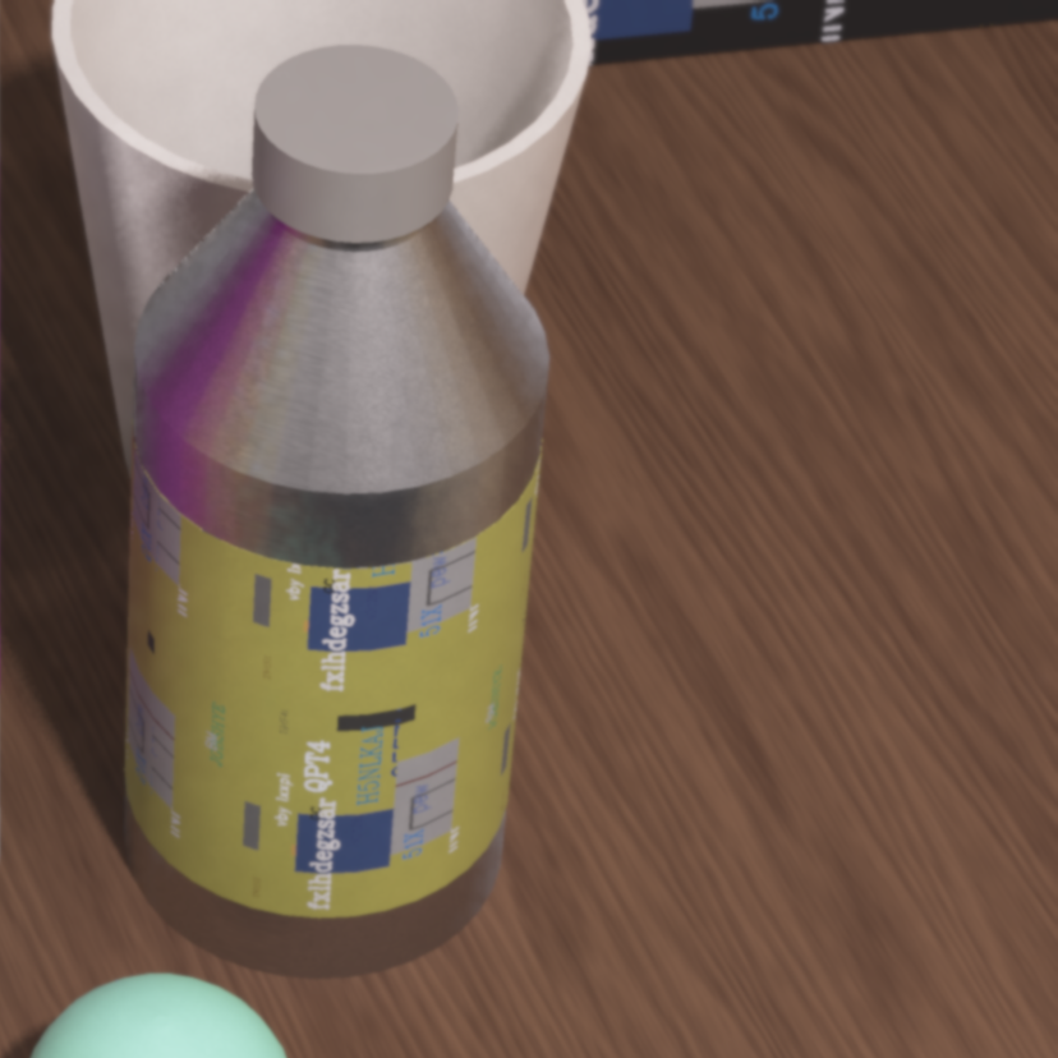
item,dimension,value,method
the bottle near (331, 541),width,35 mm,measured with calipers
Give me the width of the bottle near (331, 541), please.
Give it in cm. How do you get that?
Real size = 3.5 cm (your figure)
No estimate is needed, so the answer is 3.5 cm.
